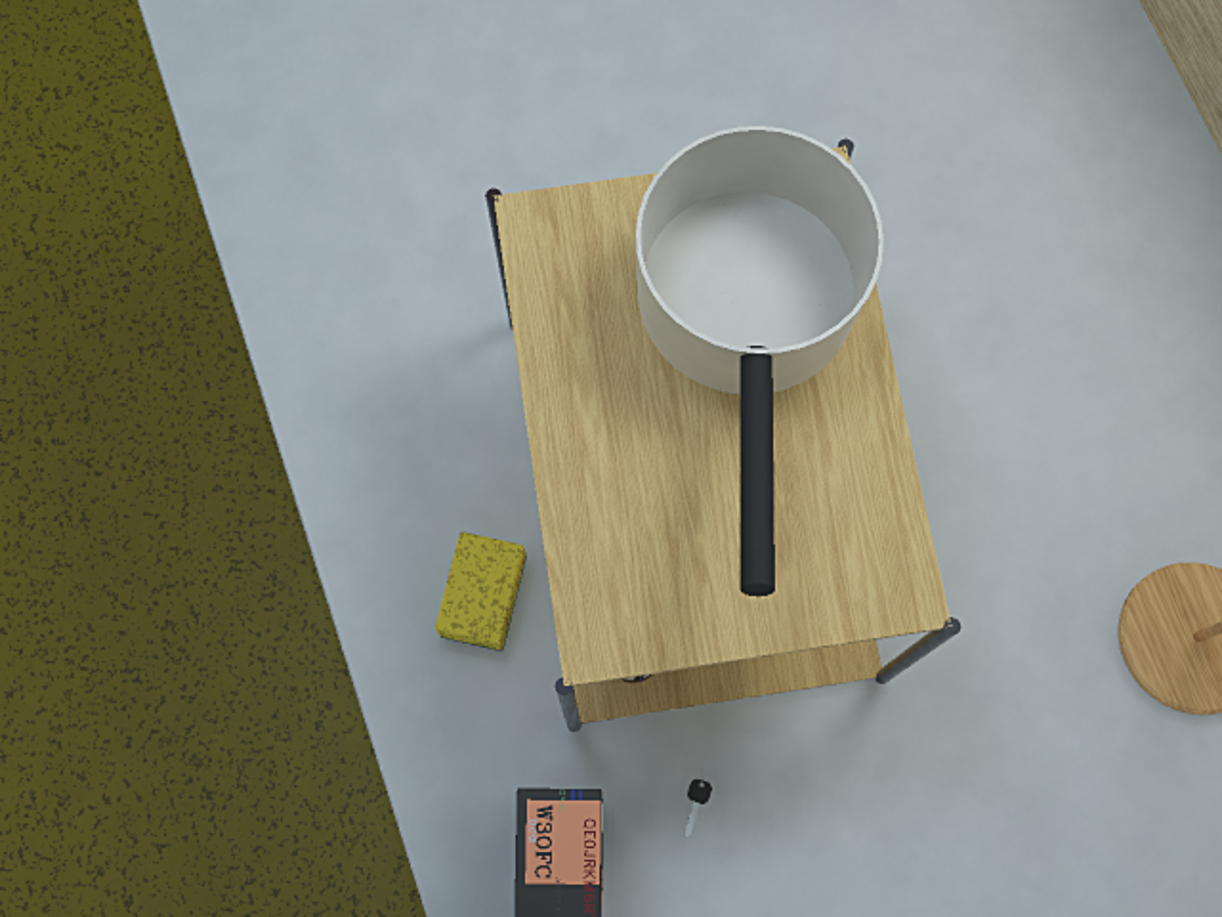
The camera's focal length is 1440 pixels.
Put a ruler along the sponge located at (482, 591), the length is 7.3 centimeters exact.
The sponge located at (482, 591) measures 4.8 centimeters across.
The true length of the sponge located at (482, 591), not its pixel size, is 7.3 centimeters.
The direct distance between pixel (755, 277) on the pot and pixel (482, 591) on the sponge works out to 30.1 centimeters.
